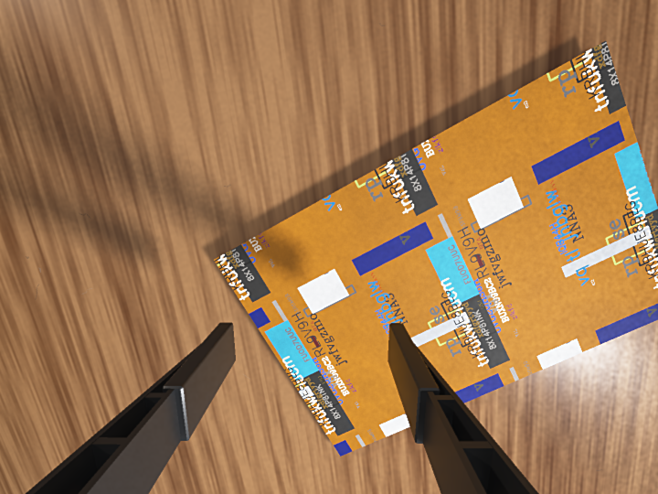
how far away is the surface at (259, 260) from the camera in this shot 16.4 cm
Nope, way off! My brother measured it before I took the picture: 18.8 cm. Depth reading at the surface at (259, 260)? 18.8 cm
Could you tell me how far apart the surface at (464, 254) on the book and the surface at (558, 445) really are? 20.2 cm
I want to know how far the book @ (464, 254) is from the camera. 18.4 cm
